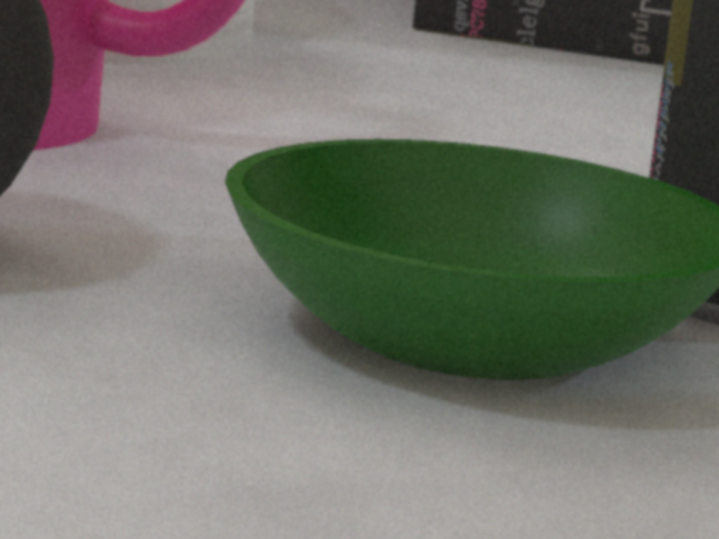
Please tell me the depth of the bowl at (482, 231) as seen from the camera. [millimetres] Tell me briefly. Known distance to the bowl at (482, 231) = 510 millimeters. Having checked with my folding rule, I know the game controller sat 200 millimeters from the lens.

Depth: 510 millimeters.

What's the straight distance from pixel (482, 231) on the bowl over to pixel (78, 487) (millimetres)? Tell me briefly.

It comes to 139 millimeters.

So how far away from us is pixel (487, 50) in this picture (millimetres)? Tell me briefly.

It's 739 millimeters away.

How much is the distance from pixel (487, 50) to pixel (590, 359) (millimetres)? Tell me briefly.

It comes to 296 millimeters.

